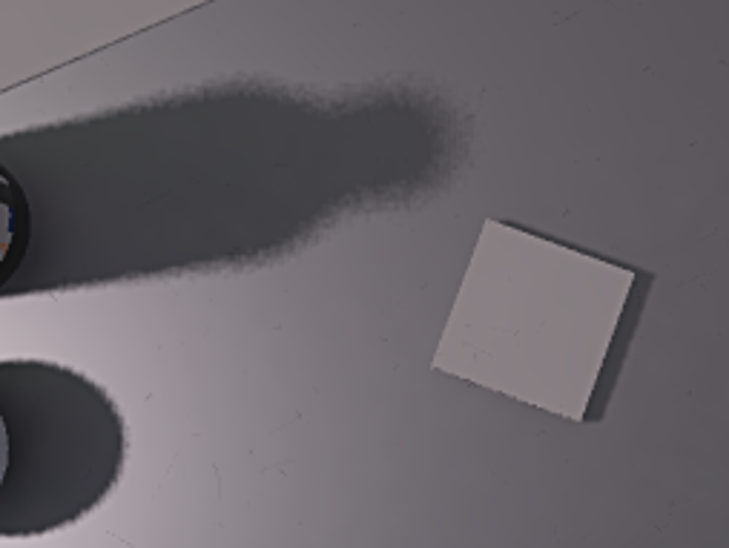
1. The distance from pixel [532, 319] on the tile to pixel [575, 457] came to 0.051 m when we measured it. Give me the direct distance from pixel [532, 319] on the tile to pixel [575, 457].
0.051 m.
